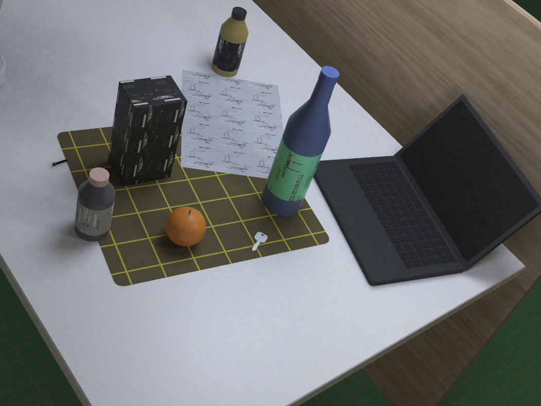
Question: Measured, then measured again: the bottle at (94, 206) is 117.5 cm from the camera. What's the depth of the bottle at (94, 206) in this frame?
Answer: Based on your figure, 117.5 cm.

